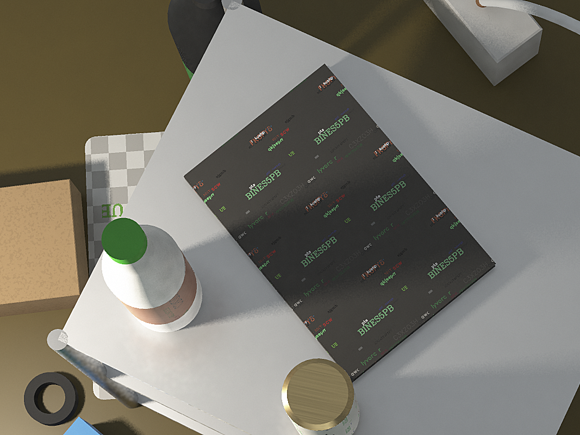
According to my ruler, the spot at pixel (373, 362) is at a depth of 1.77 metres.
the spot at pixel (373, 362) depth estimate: 1.77 metres
